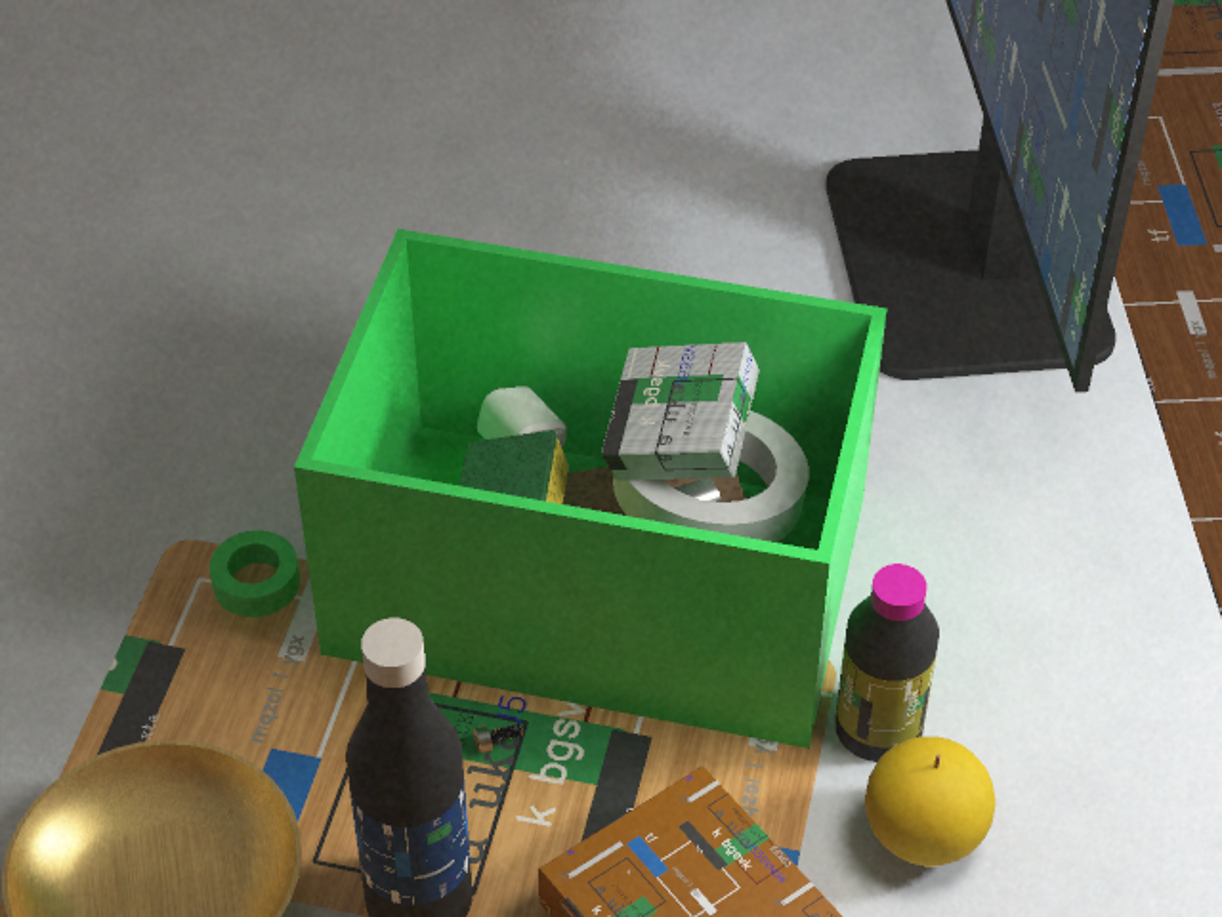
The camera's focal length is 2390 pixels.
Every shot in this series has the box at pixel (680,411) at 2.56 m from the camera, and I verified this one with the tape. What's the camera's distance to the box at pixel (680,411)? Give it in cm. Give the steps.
Distance from the camera ≈ 256.0 cm (from the question)
So the depth is 256.0 cm.
